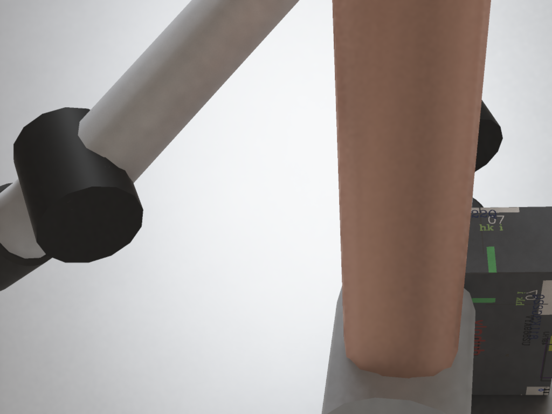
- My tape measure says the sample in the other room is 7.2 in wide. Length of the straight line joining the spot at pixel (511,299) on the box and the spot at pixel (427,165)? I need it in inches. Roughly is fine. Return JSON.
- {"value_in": 12}
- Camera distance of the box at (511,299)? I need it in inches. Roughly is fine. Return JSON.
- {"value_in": 35}
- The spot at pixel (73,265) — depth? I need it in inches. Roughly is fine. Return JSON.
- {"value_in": 44}
